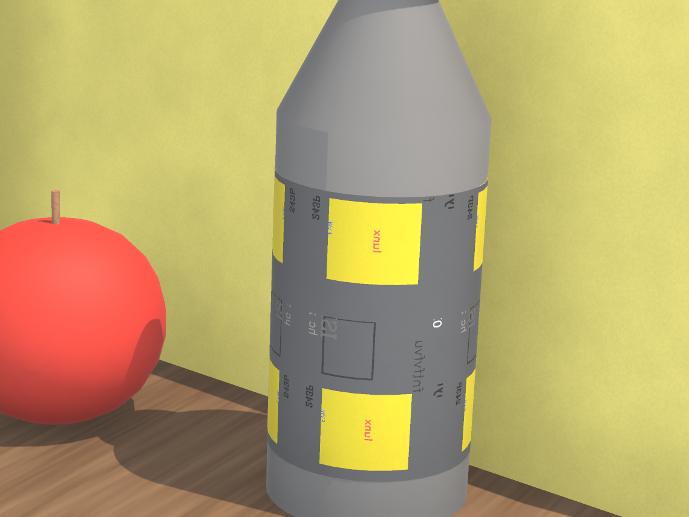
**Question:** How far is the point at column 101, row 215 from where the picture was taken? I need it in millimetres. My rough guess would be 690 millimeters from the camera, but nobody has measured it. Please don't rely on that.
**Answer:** 577 millimeters

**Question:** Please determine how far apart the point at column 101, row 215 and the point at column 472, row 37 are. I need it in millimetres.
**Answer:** 172 millimeters

